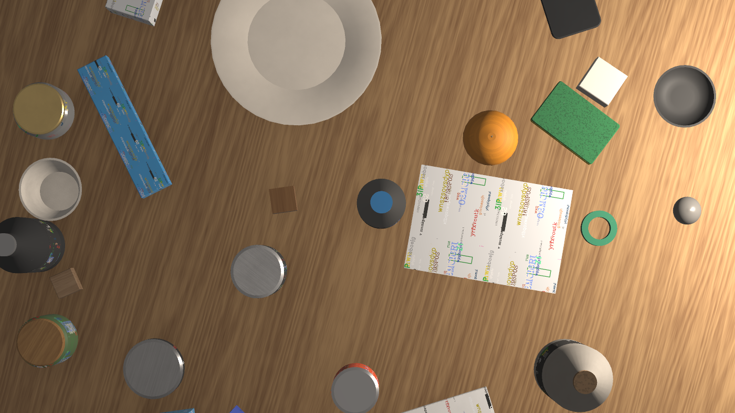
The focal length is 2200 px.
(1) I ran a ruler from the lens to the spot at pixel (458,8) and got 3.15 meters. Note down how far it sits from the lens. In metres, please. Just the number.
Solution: 3.15
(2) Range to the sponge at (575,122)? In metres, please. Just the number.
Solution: 3.12
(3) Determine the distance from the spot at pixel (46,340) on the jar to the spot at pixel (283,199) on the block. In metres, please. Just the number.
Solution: 0.39
